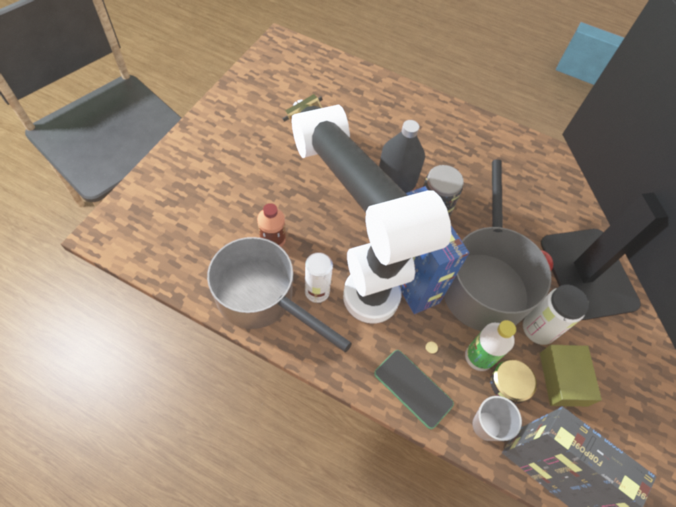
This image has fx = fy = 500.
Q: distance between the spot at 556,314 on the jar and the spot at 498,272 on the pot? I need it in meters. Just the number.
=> 0.21
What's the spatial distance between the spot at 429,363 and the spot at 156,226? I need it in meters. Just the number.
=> 0.69
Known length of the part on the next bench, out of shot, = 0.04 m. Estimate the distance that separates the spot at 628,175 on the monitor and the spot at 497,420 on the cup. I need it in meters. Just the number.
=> 0.55
